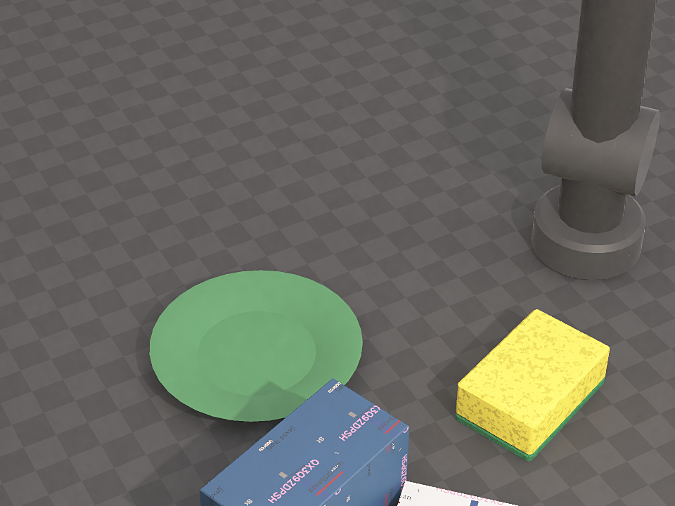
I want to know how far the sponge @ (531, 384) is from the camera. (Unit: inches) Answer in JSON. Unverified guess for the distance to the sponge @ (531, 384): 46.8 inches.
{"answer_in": 39.4}
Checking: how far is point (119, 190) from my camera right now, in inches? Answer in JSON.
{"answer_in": 47.8}
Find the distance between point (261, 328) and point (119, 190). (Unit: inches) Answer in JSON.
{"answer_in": 8.1}
